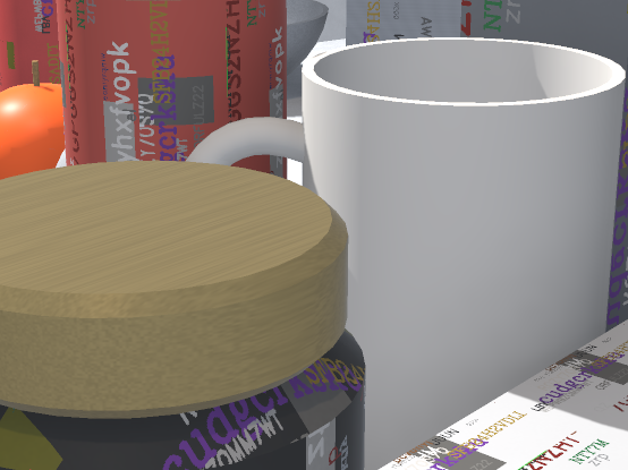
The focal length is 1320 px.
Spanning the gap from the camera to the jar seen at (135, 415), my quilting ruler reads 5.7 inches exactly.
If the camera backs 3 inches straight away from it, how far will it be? 8.7 inches.
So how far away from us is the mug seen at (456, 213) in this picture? 12.2 inches.
